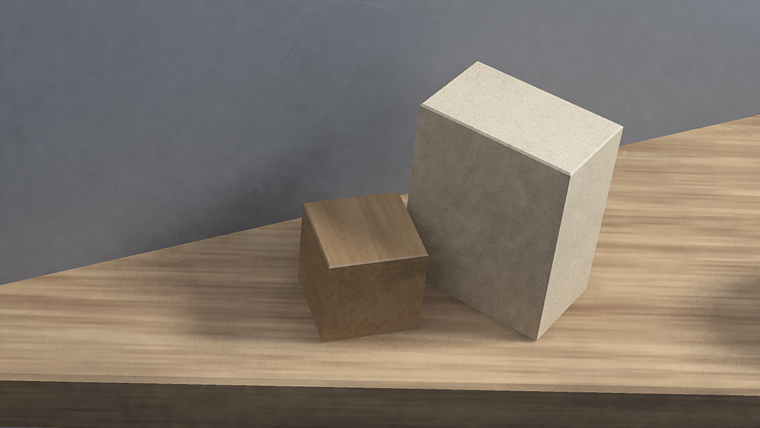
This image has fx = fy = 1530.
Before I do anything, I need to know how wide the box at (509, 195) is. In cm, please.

Probably around 8.5 centimeters.

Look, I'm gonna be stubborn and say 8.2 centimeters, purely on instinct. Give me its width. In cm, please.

Close to 8.5 centimeters.

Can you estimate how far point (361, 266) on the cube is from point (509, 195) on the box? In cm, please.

Just about 6.4 centimeters.

